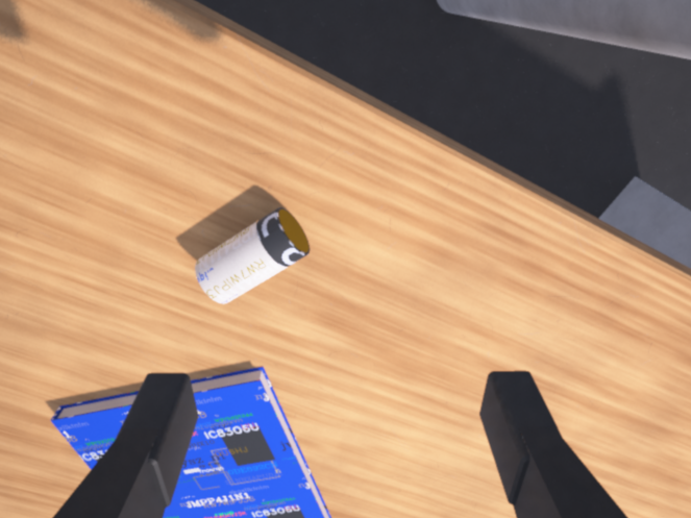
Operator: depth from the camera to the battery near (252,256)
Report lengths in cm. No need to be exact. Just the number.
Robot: 21
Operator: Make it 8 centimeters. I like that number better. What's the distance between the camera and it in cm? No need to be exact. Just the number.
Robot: 21
